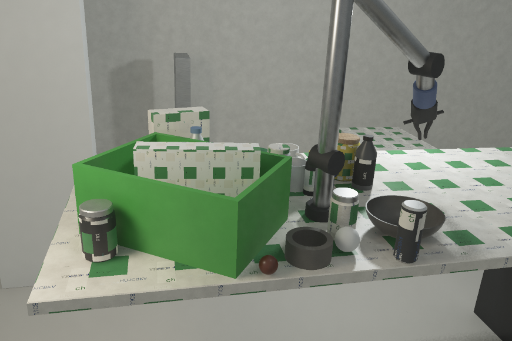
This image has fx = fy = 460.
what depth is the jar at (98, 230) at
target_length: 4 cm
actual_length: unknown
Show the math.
Real size ≈ 13.0 cm
Edge pixels: (95, 198), (101, 262)
Apparent size = sqrt((101 - 95)^2 + (262 - 198)^2) = 64 px
Depth = focal length * real size / apparent size = 460 * 13.0 / 64 = 93.4 cm
